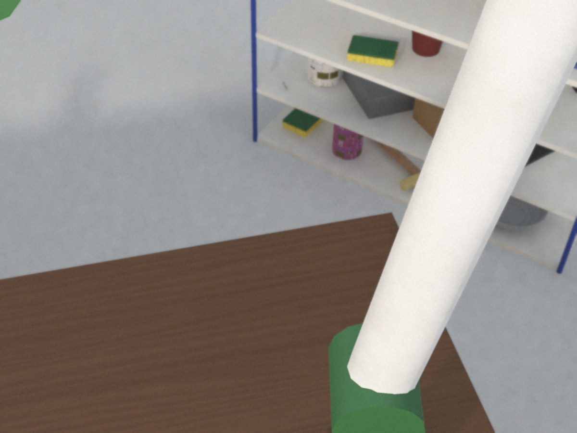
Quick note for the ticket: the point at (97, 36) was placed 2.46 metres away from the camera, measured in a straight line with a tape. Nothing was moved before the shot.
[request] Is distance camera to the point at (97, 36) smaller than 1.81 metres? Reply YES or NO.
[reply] NO
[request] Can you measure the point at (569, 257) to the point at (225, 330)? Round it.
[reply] approximately 1.3 metres
